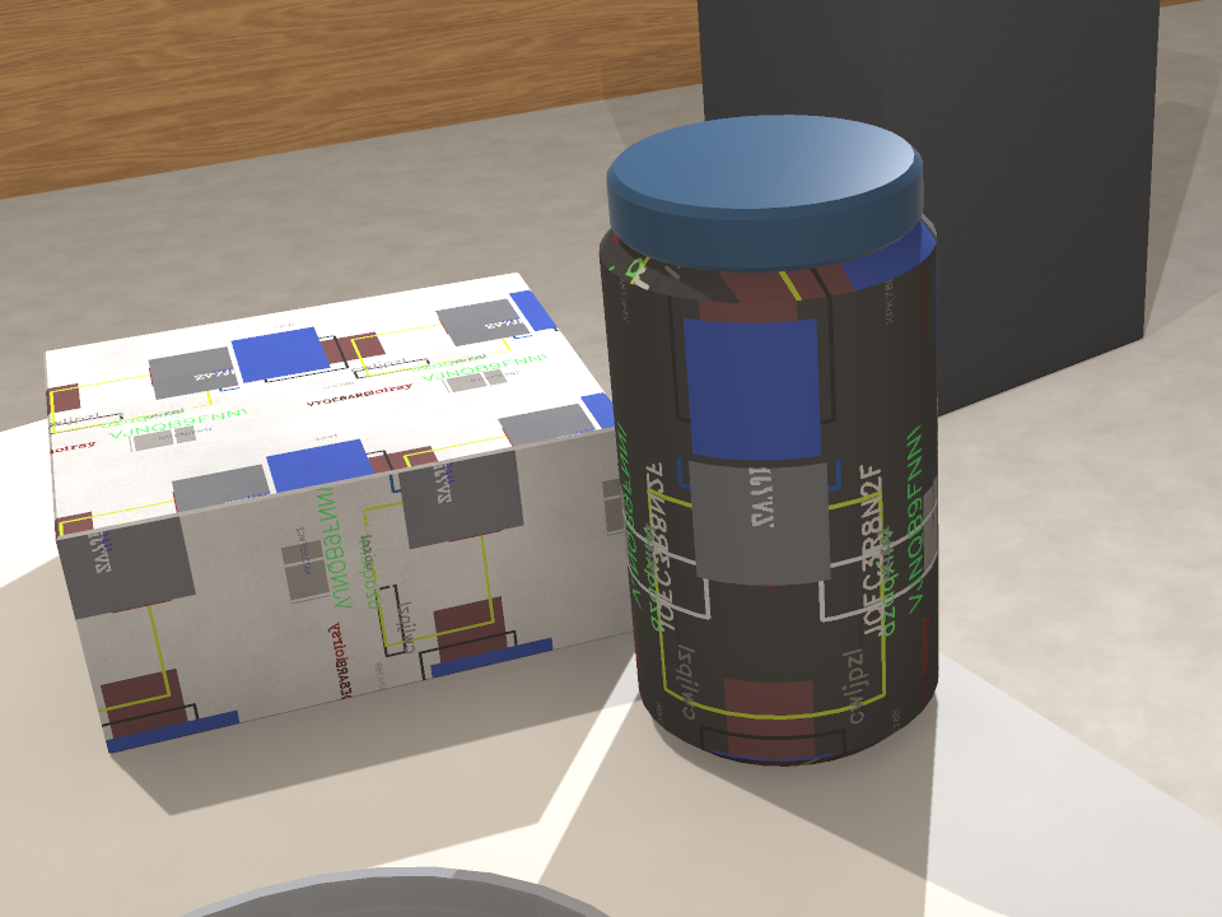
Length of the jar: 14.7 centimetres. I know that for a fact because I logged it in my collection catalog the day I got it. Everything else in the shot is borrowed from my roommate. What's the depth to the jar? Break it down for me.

Actual size = 14.7 cm (as stated)
Edges: (766, 115), (776, 765)
Size in pixels = √((776 − 766)² + (765 − 115)²) = 650 px
Focal length ≈ 1870 px
Depth = focal length × actual size / size in pixels = 1870 × 14.7 / 650 = 42.3 cm
